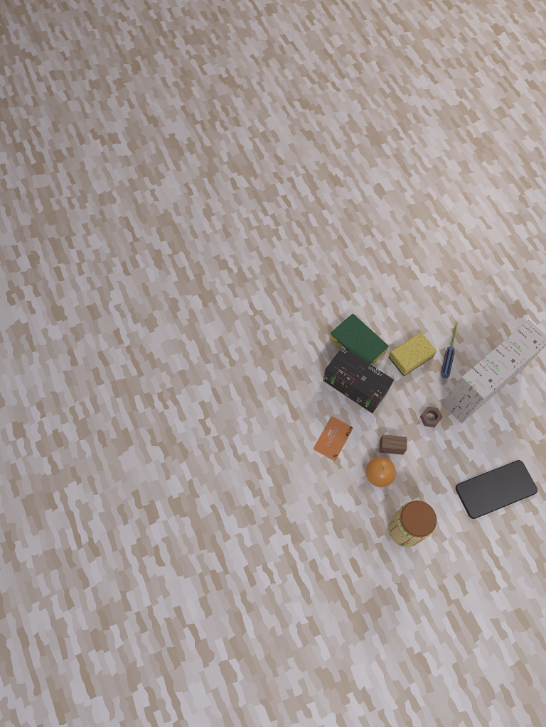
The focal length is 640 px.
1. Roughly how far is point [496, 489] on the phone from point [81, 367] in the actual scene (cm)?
Somewhere around 93.2 centimetres.
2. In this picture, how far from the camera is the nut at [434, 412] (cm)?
Around 139.2 centimetres.
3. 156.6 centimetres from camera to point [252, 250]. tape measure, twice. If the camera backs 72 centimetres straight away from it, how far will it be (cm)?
That comes to 228.6 centimetres.
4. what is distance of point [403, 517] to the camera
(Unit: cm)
That's 118.8 centimetres.
